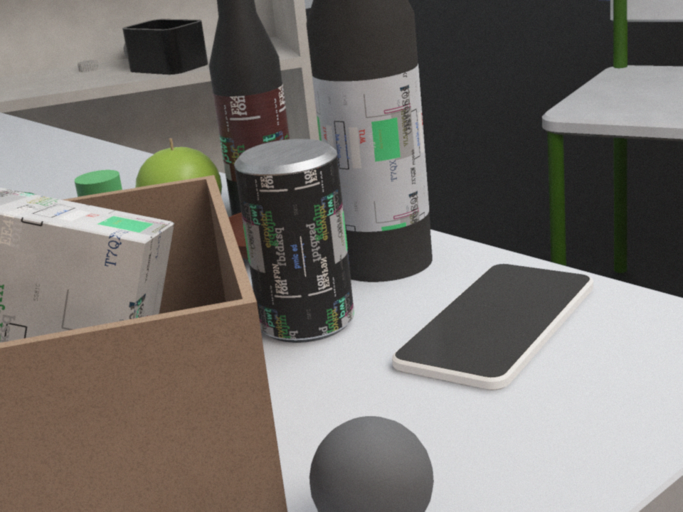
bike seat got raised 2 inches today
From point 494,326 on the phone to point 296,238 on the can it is 5 inches.
